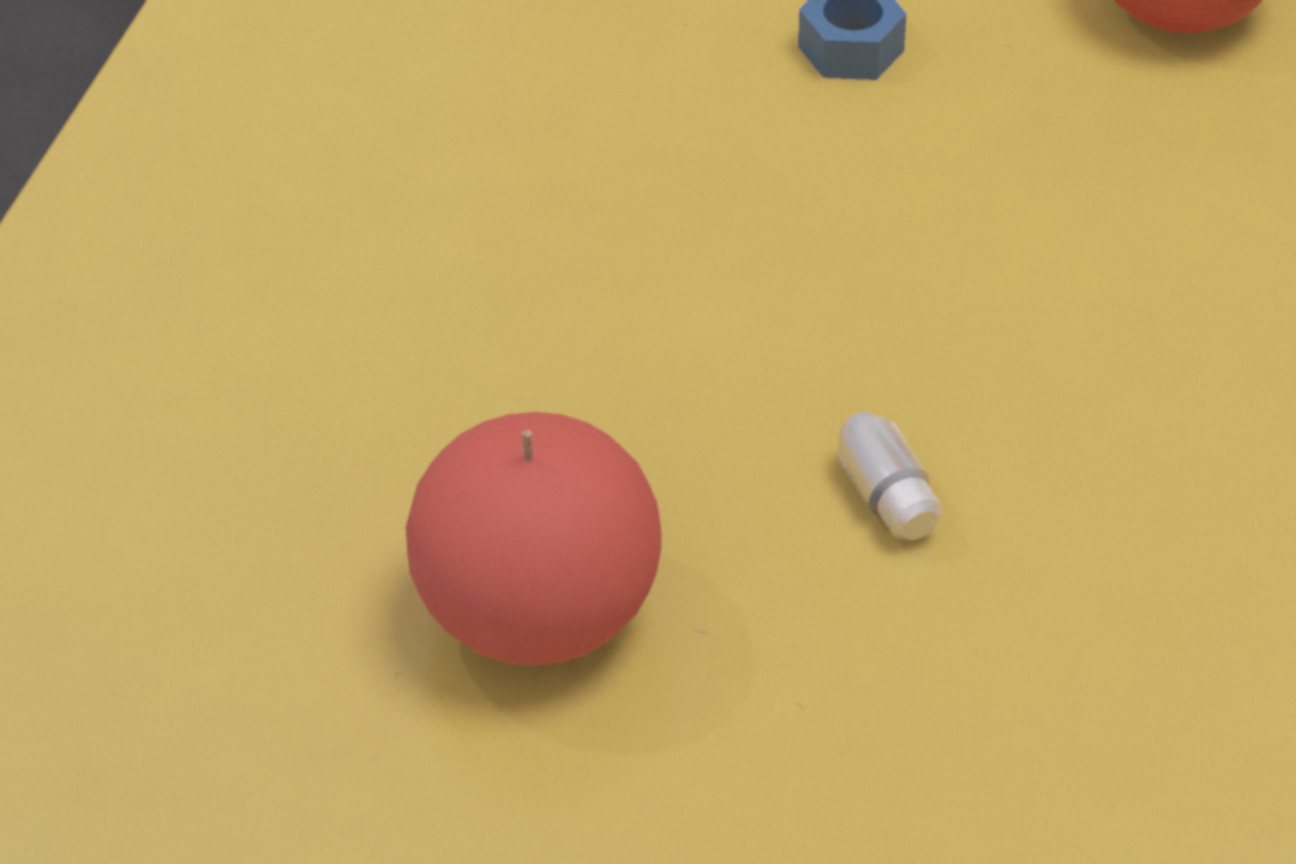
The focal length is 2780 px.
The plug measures 0.8 inches across.
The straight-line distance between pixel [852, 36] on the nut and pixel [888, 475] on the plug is 7.9 inches.
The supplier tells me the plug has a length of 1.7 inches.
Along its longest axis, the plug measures 1.7 inches.
